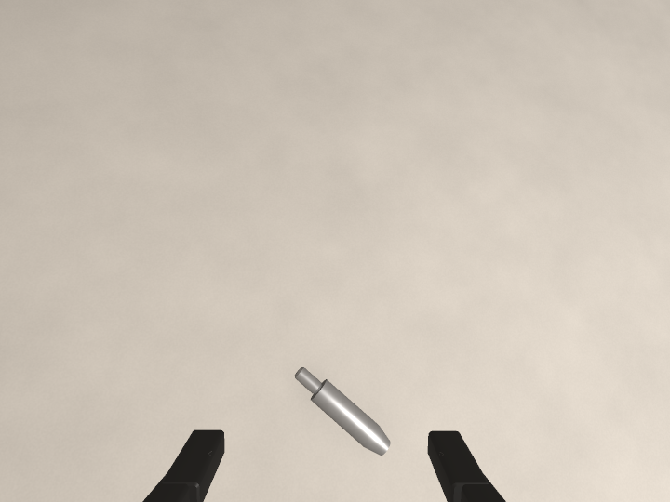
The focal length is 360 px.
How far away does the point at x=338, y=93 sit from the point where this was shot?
196mm.
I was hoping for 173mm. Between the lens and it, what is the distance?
196mm.
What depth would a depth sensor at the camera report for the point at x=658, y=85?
241mm.
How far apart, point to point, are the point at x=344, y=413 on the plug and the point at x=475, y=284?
87mm.
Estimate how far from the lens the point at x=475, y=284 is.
177mm.
